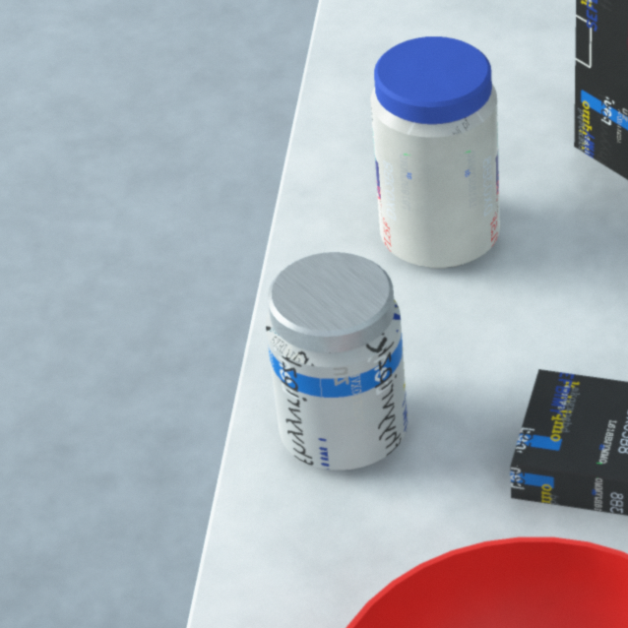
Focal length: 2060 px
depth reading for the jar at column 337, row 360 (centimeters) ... 100.4
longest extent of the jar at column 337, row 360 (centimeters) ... 11.2
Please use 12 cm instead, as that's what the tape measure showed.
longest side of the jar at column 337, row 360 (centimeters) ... 12
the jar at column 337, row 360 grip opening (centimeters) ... 7
